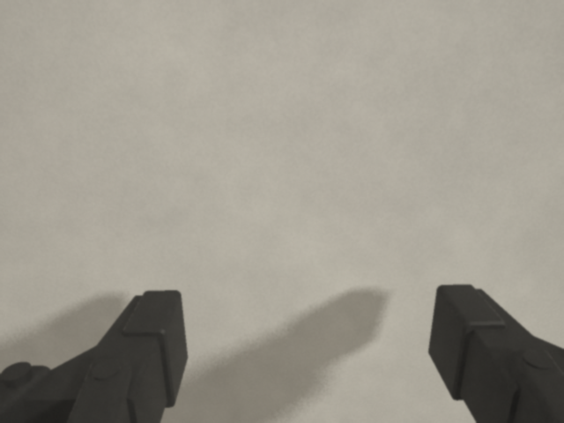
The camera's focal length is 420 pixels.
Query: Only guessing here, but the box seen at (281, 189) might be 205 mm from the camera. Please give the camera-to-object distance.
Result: 105 mm
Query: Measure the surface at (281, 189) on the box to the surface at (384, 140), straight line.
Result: 28 mm
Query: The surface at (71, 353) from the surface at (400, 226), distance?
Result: 108 mm
